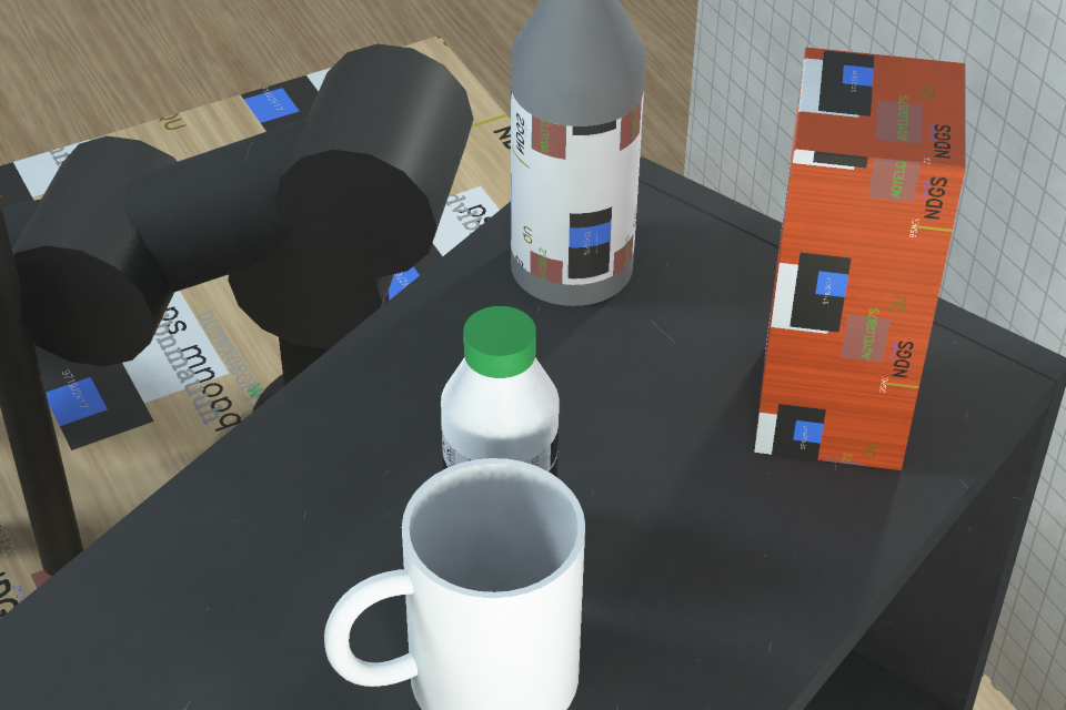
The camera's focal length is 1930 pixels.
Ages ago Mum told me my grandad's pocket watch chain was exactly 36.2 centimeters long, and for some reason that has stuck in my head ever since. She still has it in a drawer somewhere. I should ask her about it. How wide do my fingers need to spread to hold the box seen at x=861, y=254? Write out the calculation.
Distance from the camera ~ 83.8 cm
Edges: (780, 247), (943, 268)
Apparent span = sqrt((943 - 780)**2 + (268 - 247)**2) = 164 px
Physical span = distance from the camera * apparent span / focal length = 83.8 * 164 / 1930 = 7.1 cm
